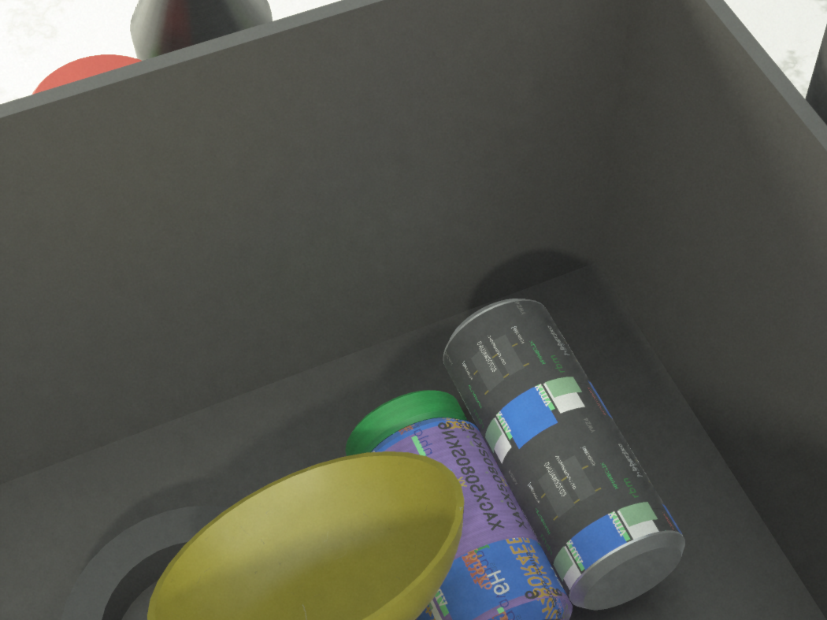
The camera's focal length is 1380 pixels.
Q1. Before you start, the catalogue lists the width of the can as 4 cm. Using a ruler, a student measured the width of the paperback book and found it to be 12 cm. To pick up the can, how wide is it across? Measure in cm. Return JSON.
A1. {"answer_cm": 4}

